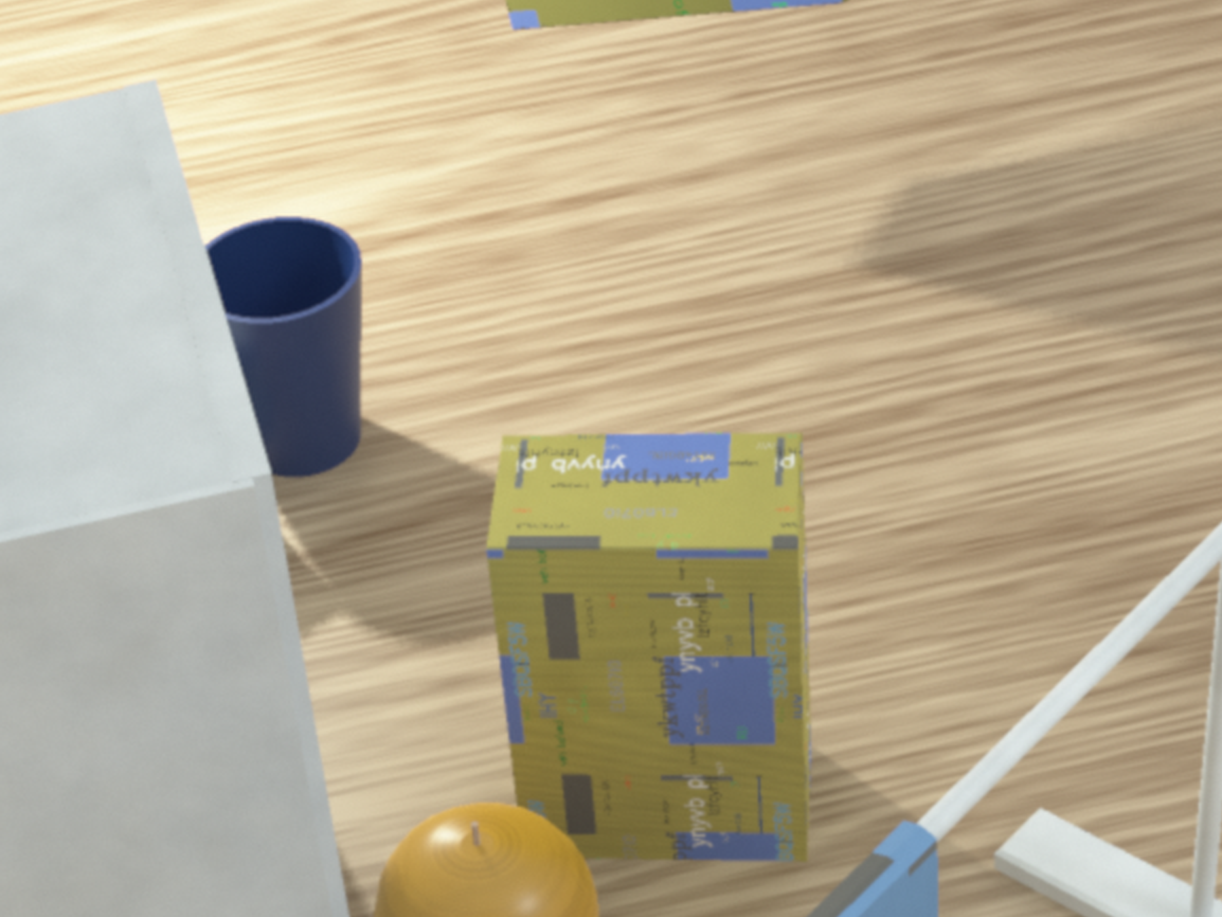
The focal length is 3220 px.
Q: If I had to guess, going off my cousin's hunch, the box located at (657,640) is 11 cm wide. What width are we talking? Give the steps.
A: Depth ≈ 117.5 cm
Edges: (499, 649), (808, 646)
Apparent size = sqrt((808 - 499)^2 + (649 - 646)^2) = 309 px
True size = depth * apparent size / focal length = 117.5 * 309 / 3220 = 11.3 cm
